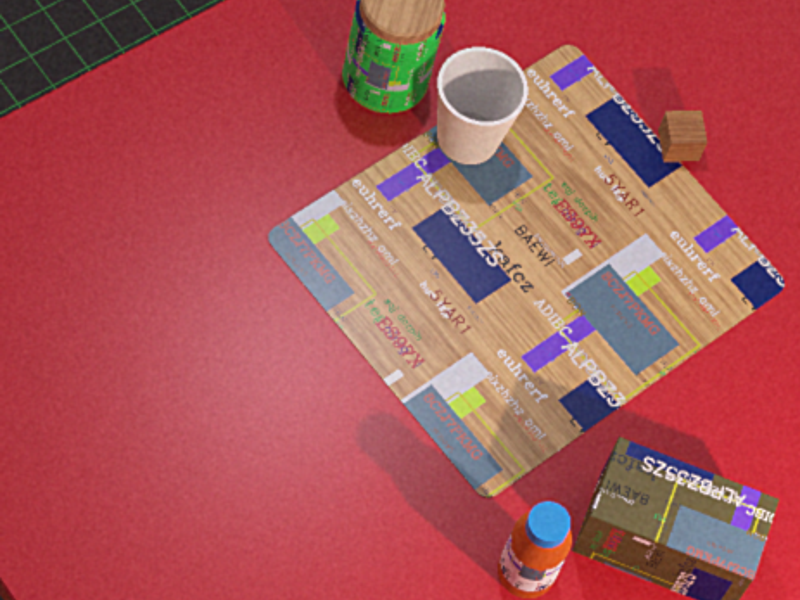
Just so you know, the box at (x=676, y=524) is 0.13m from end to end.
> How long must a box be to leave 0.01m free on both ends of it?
0.15m
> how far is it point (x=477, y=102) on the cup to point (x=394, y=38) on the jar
about 0.12m
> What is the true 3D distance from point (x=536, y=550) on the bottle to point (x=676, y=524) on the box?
about 0.11m
